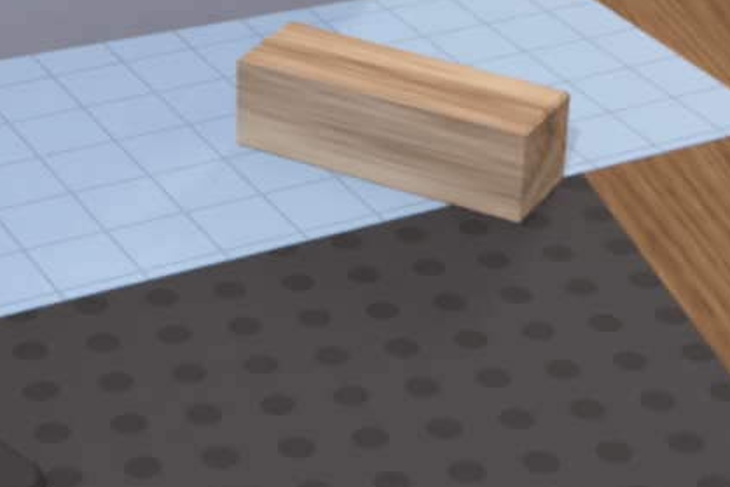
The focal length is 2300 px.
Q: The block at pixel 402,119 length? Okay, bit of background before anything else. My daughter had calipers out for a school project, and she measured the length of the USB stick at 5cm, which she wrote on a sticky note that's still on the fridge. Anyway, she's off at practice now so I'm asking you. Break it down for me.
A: Distance ≈ 62.9 cm
Edges: (238, 79), (563, 162)
Size in the image = √((563 - 238)² + (162 - 79)²) = 335 px
Real size = distance × size in the image / focal length = 62.9 × 335 / 2300 = 9.2 cm
